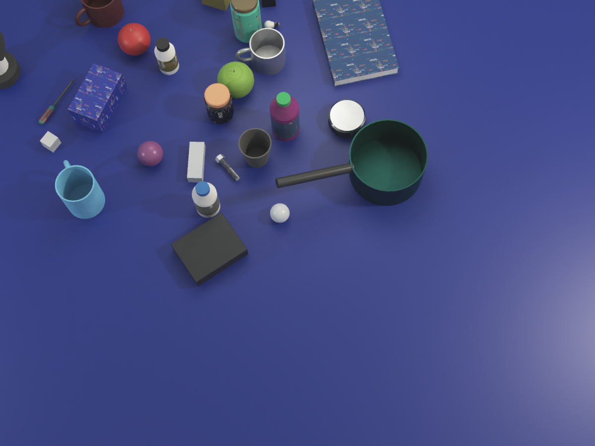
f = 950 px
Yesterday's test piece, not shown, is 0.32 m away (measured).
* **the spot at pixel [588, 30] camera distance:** 2.24 m
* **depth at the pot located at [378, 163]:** 2.13 m
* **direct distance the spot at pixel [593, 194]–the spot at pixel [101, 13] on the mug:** 1.2 m
